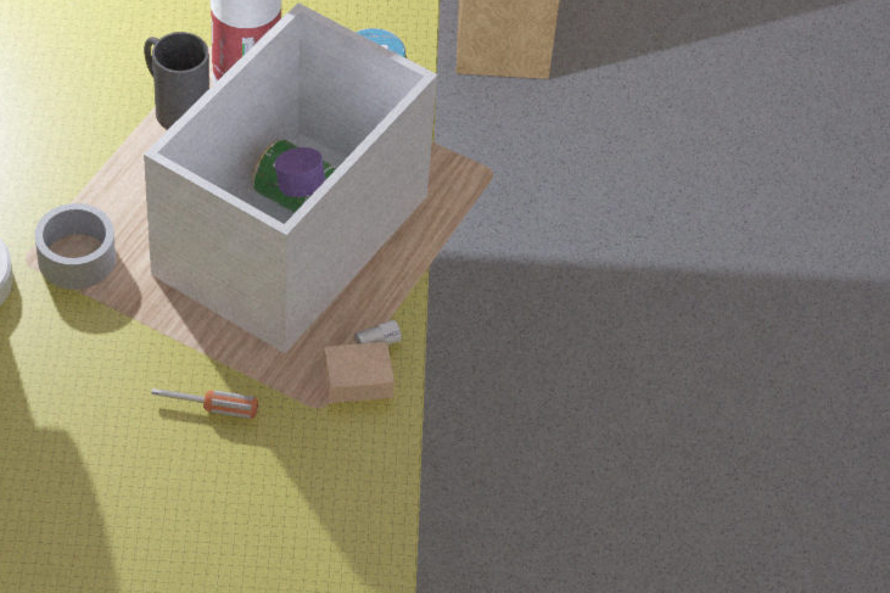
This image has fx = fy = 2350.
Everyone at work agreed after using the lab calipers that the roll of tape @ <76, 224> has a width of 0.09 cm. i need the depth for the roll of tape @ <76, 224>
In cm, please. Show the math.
0.09 cm can't be right, so I'll go by the picture.
Real span ≈ 9.4 cm
Opposite edges: (35, 246), (115, 246)
Span in pixels = 115 - 35 = 80 px
Distance from the camera = focal length × real span / span in pixels = 2350 × 9.4 / 80 = 276.1 cm
